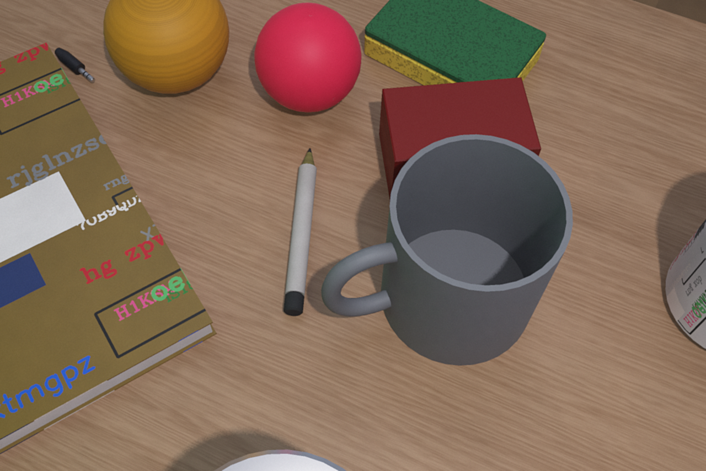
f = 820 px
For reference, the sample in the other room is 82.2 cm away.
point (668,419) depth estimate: 43.6 cm
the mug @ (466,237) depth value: 48.4 cm
